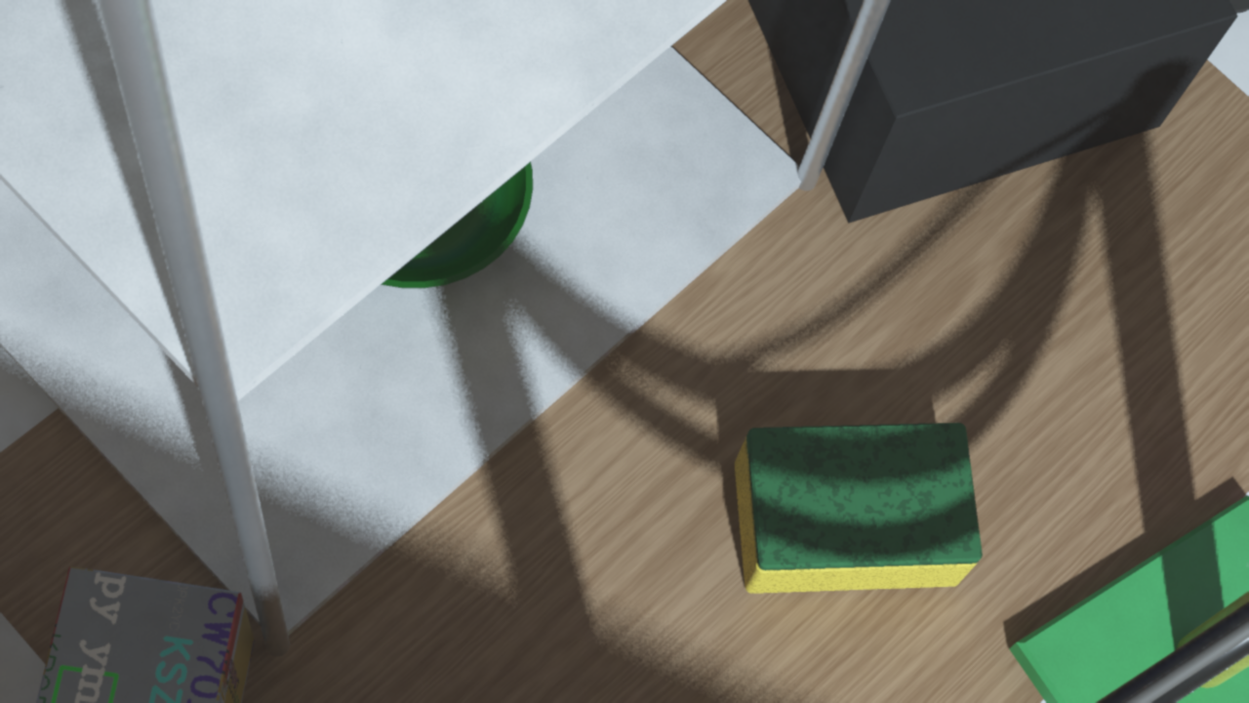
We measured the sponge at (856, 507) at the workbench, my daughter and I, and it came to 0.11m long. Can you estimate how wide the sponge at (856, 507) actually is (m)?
0.078m

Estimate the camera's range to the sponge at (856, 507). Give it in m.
0.959m

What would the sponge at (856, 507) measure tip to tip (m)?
0.11m

